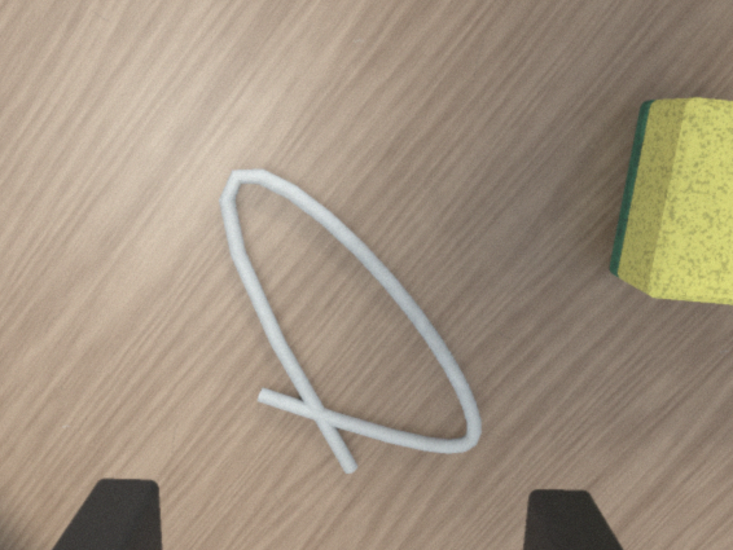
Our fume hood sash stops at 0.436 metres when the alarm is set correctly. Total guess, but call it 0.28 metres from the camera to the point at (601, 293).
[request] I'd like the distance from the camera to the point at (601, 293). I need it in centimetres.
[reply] 22.5 cm.
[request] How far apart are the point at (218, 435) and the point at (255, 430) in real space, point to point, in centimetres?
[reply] 1.3 cm.
